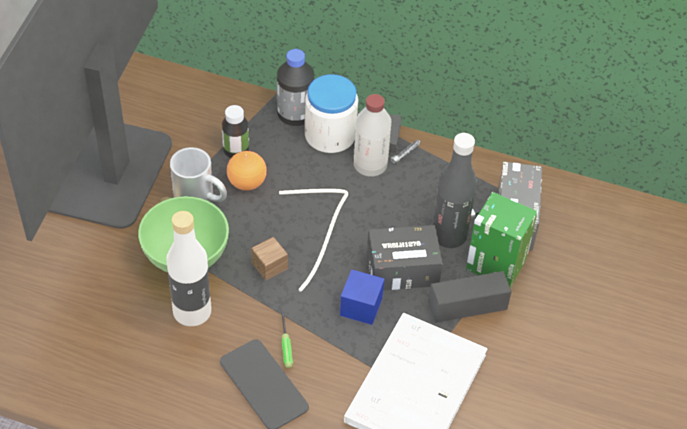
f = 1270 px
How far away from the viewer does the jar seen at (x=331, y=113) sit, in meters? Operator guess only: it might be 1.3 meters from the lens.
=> 2.14 meters
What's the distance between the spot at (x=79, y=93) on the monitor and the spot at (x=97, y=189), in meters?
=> 0.24 meters
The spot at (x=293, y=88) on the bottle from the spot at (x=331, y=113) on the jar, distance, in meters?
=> 0.09 meters
